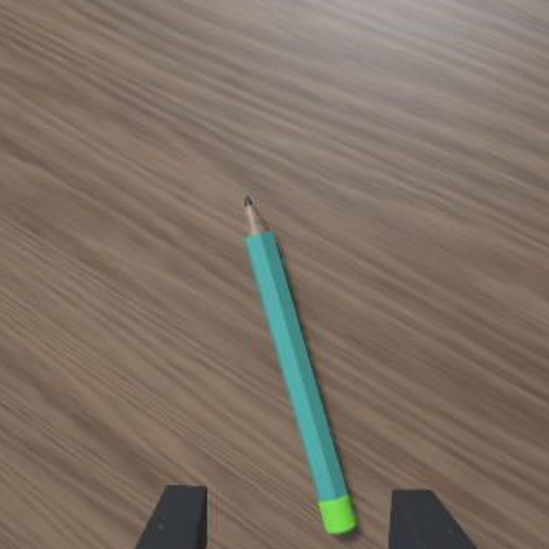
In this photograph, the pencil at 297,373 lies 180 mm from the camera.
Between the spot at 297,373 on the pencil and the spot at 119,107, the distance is 104 mm.
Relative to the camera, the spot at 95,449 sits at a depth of 216 mm.
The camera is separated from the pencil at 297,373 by 180 mm.
